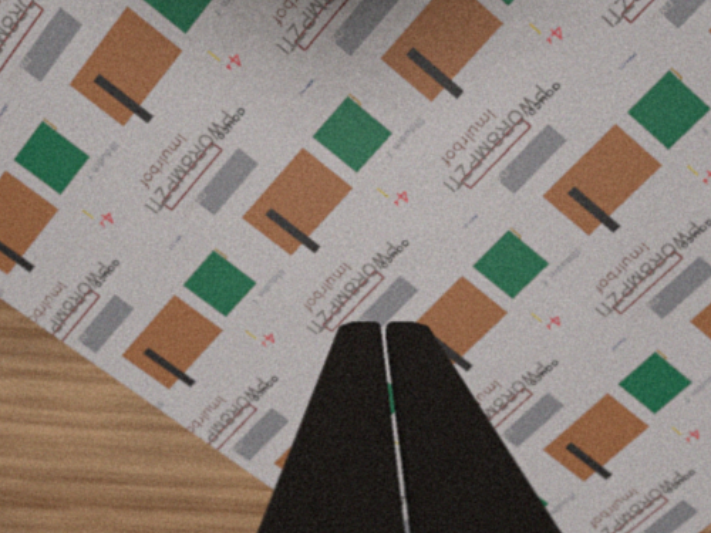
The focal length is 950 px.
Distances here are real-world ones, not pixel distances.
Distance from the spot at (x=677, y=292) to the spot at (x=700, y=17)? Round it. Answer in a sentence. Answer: They're about 8 centimeters apart.
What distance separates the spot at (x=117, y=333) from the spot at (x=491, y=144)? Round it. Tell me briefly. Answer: Around 12 centimeters.
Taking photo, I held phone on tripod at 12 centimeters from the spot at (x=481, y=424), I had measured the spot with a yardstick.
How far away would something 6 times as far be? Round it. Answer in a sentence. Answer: It works out to 72 centimeters.
